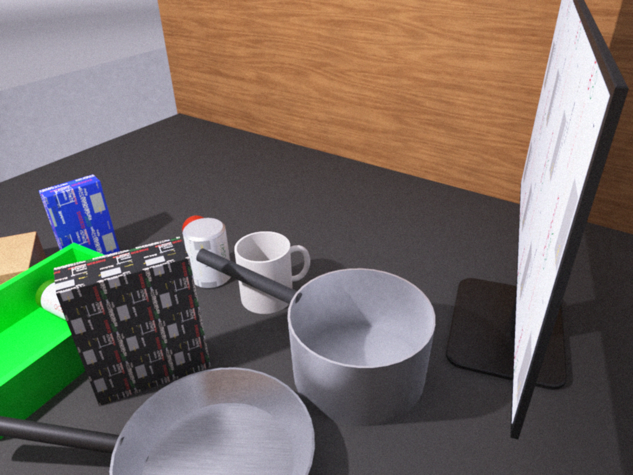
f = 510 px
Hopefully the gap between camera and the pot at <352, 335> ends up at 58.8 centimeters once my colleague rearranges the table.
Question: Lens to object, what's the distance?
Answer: The distance from the camera to the pot at <352, 335> is 81.6 centimeters.

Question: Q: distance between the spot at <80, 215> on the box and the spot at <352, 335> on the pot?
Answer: A straight line from the spot at <80, 215> on the box to the spot at <352, 335> on the pot would be 53.7 centimeters long.

